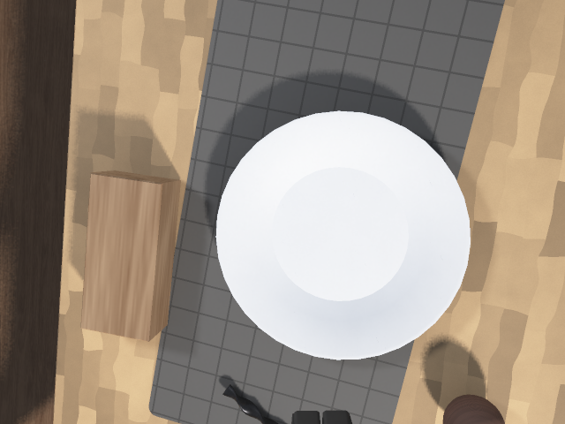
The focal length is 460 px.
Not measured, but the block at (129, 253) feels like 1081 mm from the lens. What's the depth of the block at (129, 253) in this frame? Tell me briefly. Around 341 mm.
